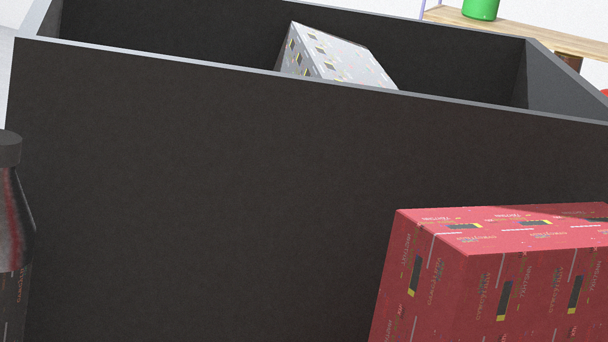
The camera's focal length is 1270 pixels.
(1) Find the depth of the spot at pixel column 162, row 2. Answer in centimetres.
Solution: 96.7 cm
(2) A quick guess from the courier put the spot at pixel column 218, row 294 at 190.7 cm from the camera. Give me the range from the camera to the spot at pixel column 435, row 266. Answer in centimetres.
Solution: 64.9 cm
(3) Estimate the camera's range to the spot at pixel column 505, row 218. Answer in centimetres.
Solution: 69.5 cm
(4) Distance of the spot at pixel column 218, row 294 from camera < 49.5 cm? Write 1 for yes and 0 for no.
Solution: 0
